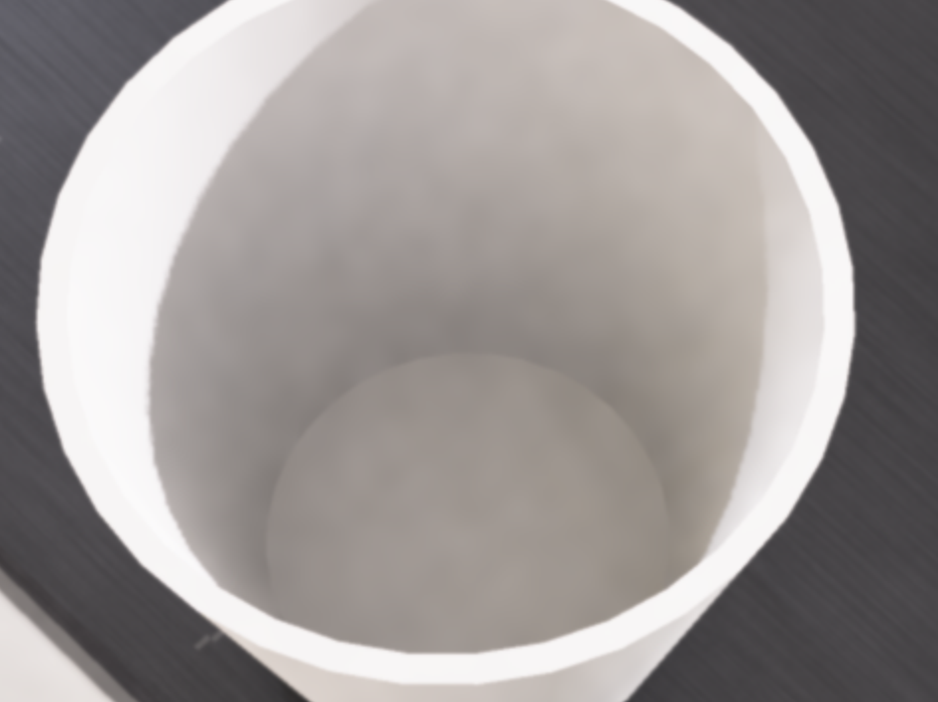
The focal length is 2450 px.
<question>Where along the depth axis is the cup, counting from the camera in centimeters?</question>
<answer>32.3</answer>
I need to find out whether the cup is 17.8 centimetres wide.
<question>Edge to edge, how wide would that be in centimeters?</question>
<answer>8.3</answer>
